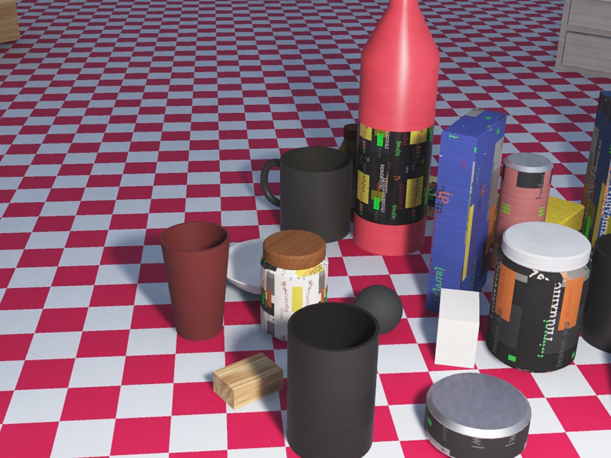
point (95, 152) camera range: 129.7 centimeters.
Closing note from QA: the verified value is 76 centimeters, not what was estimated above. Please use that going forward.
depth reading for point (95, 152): 76 centimeters.
